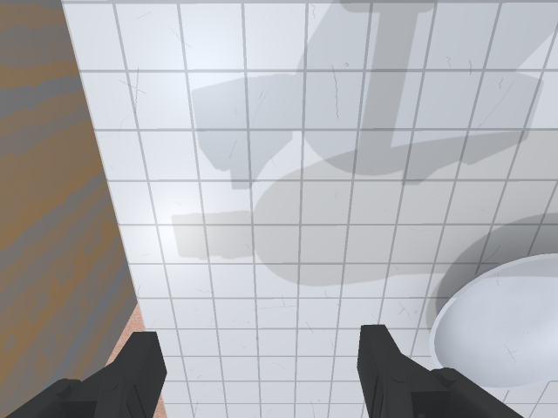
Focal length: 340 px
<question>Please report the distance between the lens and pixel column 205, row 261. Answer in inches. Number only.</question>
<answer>8</answer>
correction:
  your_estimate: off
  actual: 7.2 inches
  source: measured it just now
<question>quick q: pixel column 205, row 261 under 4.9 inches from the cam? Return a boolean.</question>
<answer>false</answer>
